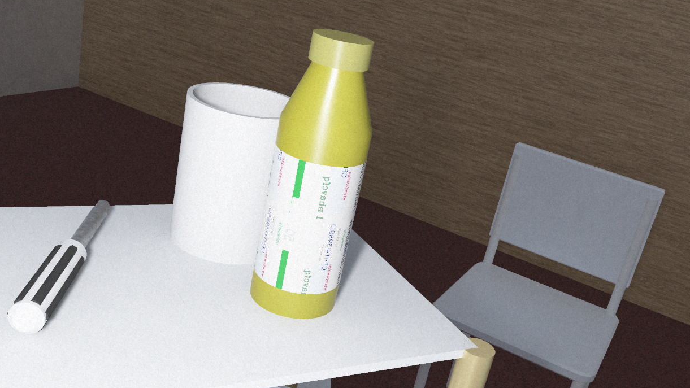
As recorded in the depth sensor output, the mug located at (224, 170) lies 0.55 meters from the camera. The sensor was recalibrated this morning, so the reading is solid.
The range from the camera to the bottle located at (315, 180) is 0.485 meters.
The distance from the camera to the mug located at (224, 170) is 0.55 meters.
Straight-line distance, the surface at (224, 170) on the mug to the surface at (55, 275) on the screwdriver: 0.142 meters.
